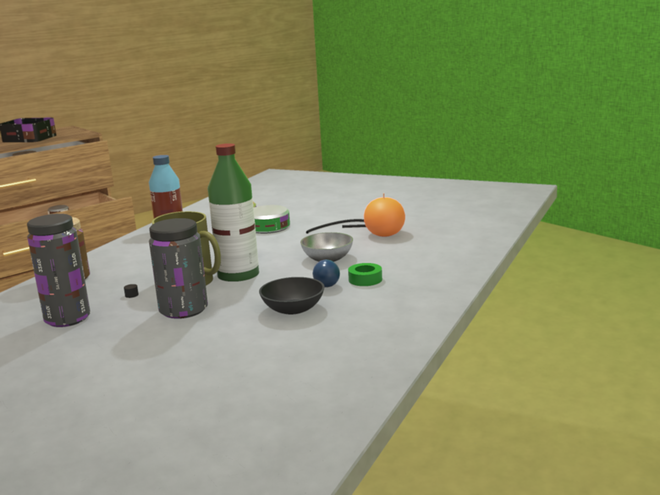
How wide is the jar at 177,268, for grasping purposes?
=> approx. 71 mm
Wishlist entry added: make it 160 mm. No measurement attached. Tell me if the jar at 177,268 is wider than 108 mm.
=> no
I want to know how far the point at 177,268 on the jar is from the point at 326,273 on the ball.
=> approx. 227 mm
